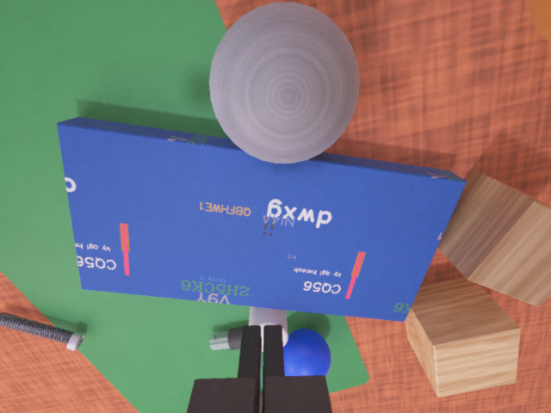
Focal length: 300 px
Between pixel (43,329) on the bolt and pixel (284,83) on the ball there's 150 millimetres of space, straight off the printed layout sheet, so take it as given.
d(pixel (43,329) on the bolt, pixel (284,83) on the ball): 150 millimetres
